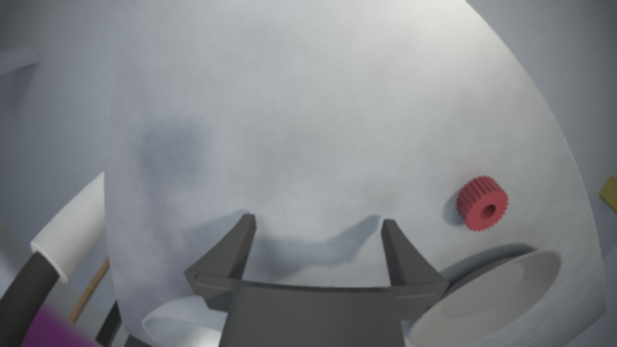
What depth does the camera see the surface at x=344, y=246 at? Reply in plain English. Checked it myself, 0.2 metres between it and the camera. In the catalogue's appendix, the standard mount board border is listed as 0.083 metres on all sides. 0.2 metres.
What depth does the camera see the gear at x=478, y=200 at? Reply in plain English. It's 0.146 metres away.
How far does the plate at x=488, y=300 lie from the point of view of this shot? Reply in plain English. It's 0.243 metres away.
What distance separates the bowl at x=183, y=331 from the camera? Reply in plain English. 0.273 metres.
